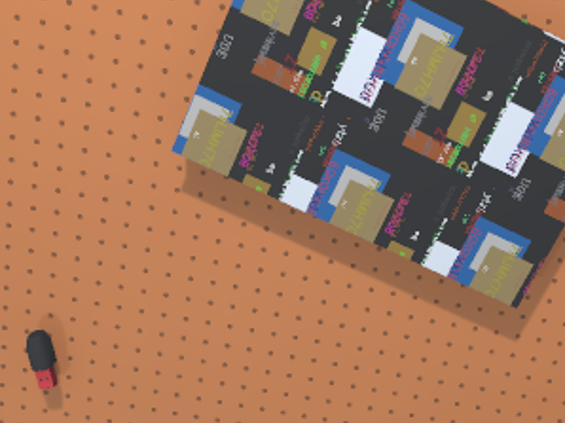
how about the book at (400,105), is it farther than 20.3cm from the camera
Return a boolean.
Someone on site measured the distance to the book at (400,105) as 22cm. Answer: True.
